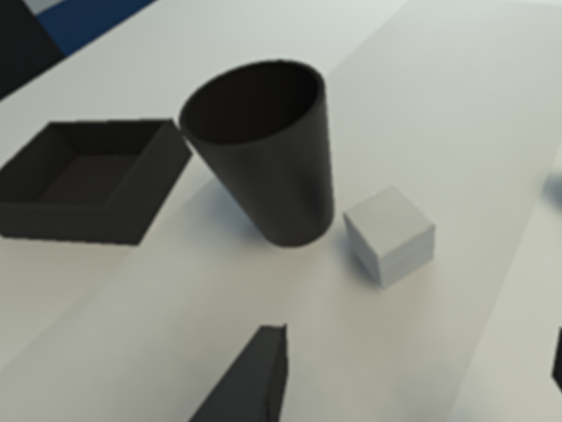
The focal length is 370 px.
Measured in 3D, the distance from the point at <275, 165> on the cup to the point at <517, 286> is 14 centimeters.
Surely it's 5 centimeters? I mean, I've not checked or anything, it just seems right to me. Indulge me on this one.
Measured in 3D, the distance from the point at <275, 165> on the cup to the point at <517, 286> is 14 centimeters.
